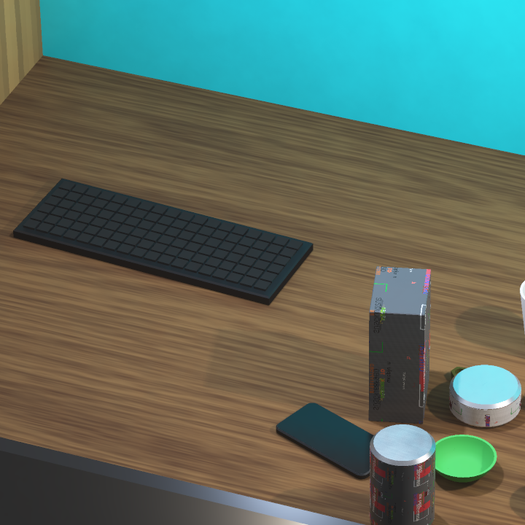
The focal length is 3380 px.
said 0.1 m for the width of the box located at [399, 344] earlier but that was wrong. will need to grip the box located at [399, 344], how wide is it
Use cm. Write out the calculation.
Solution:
Depth ≈ 392.9 cm
Endpoints: (369, 344), (429, 345)
Size in the image = sqrt((429 - 369)^2 + (345 - 344)^2) = 60 px
Actual size = depth * size in the image / focal length = 392.9 * 60 / 3380 = 7.0 cm
